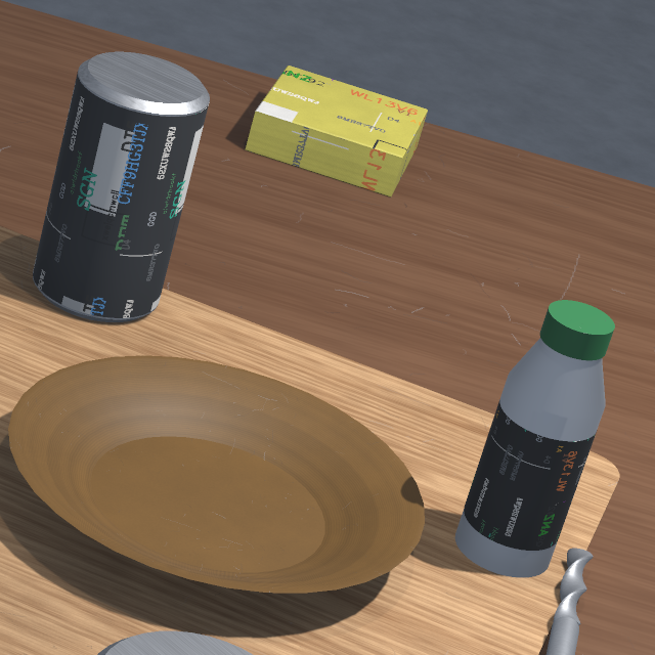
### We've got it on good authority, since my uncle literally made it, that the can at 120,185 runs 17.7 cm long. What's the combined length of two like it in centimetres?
35.4 cm

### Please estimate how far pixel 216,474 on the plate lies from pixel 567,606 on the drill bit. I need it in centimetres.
22.4 cm

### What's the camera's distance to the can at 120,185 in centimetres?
161.1 cm

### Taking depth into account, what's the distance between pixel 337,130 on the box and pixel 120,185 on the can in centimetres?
38.3 cm

